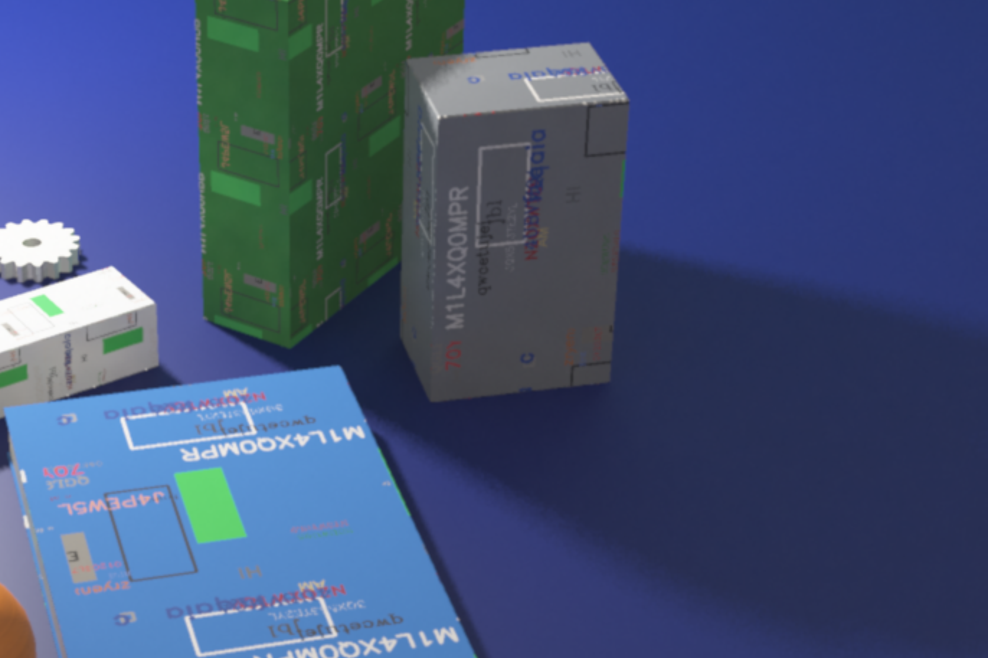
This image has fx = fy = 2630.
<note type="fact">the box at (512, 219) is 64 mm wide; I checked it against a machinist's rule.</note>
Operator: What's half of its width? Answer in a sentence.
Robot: Going by the figure you gave, it's 32 mm.
